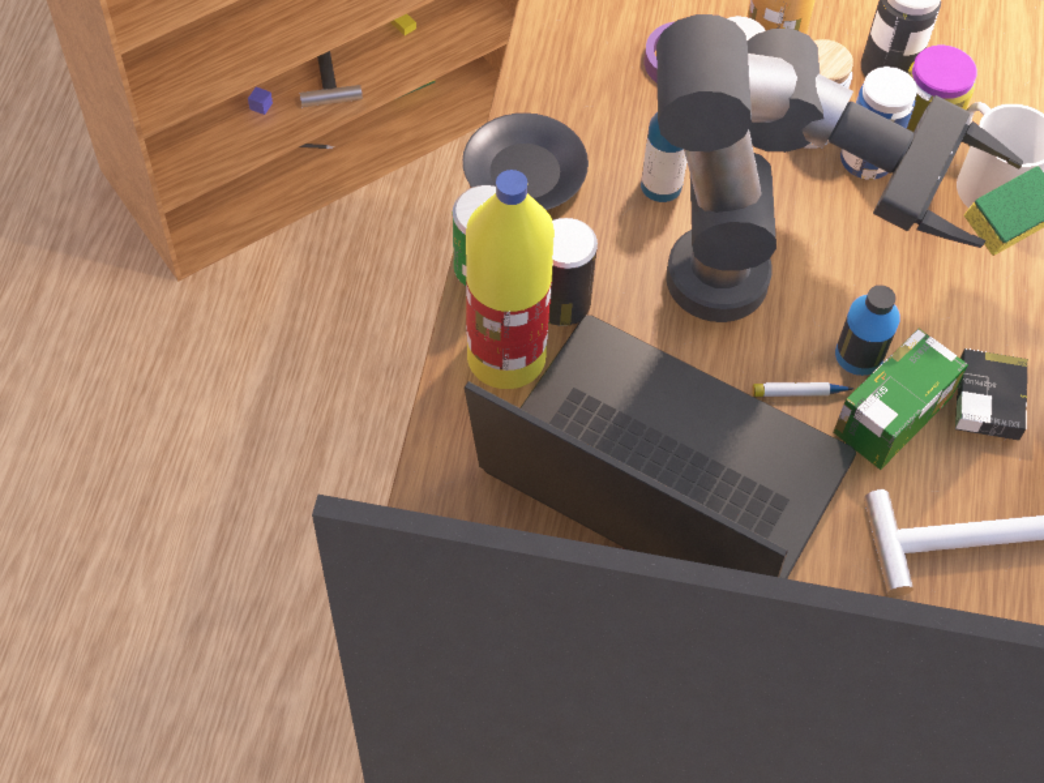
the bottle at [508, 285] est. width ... 0.09 meters
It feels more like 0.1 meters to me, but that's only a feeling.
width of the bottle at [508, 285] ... 0.09 meters
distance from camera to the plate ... 1.95 meters
